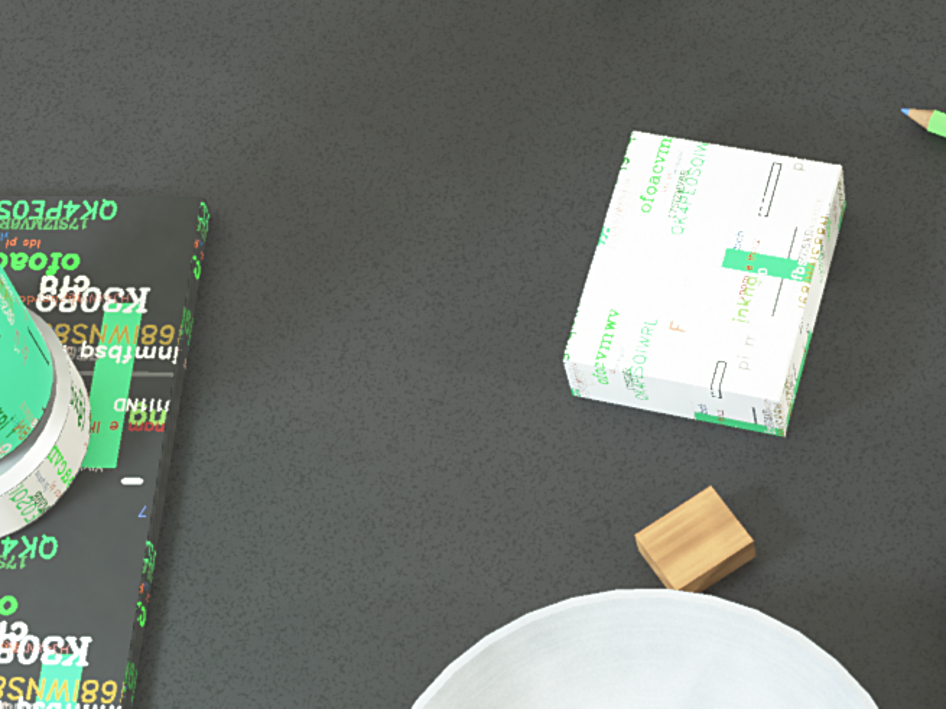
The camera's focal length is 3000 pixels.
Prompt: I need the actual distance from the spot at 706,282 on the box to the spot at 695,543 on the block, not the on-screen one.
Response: 9.1 centimeters

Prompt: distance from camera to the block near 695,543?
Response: 99.3 centimeters

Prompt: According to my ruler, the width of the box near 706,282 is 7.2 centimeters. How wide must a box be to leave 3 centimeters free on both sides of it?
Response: 13.2 centimeters

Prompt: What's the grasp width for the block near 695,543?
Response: 3 centimeters

